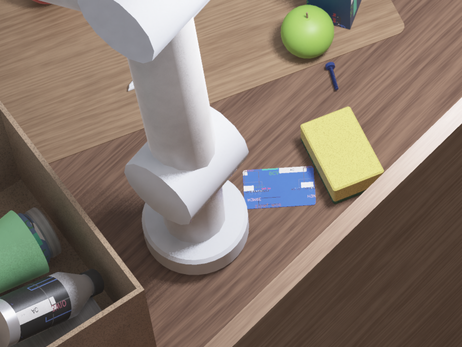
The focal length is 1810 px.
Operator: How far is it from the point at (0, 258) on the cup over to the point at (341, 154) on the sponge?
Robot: 1.4 ft
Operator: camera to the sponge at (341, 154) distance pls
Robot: 7.1 ft
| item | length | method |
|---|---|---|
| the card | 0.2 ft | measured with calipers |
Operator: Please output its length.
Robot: 0.2 ft
